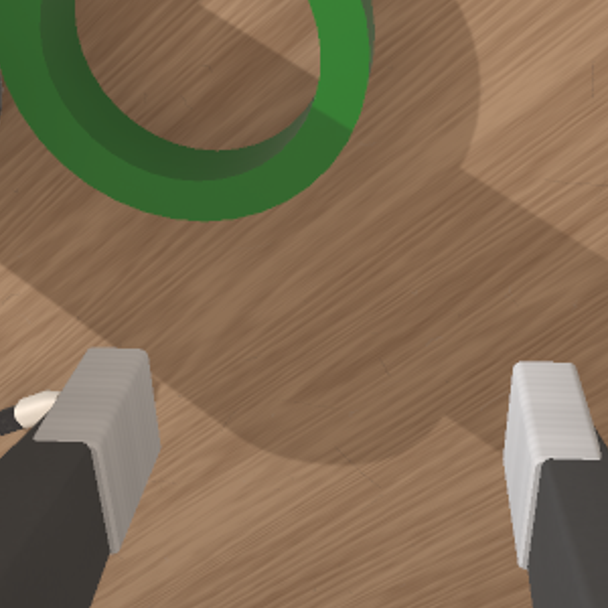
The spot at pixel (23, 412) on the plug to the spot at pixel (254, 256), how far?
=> The distance is about 4.3 inches.
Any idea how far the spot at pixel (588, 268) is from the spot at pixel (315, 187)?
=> About 3.8 inches apart.
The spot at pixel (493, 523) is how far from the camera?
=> Roughly 12.9 inches from the viewpoint.
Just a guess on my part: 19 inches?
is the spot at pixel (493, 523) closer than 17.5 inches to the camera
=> yes
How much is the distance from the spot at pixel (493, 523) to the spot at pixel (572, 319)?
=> Approximately 4 inches.
